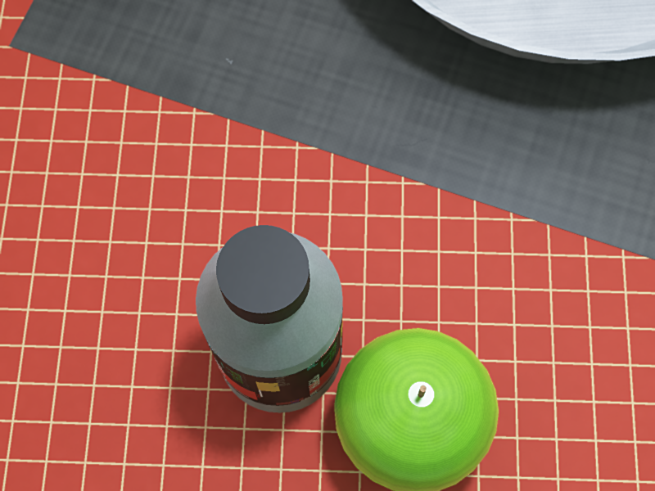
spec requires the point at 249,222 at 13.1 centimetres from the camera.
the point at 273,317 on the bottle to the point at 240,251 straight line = 2.4 centimetres.
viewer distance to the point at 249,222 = 46 centimetres.
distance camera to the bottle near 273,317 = 33.9 centimetres.
